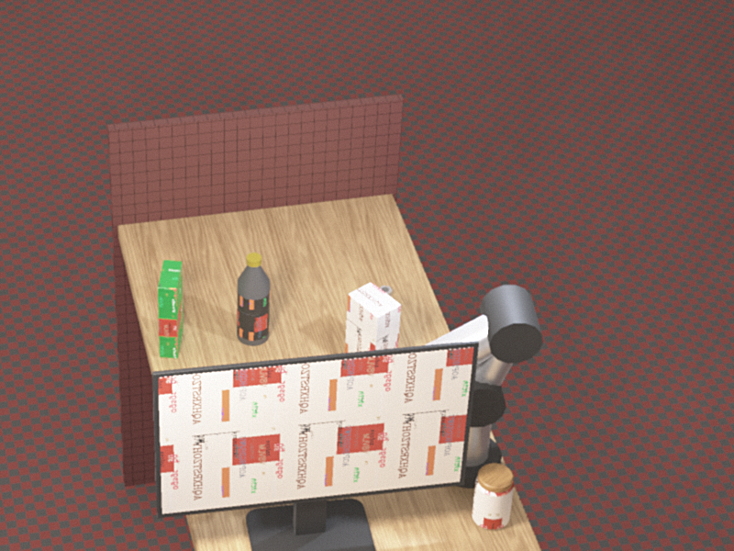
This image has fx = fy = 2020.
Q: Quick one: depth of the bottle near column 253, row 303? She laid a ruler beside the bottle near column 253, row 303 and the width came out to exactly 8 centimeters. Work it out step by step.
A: Real size ≈ 8.0 cm (given)
Edges: (237, 299), (269, 299)
Size in the image = 269 - 237 = 32 px
Depth = focal length × real size / size in the image = 2020 × 8.0 / 32 = 505.0 cm
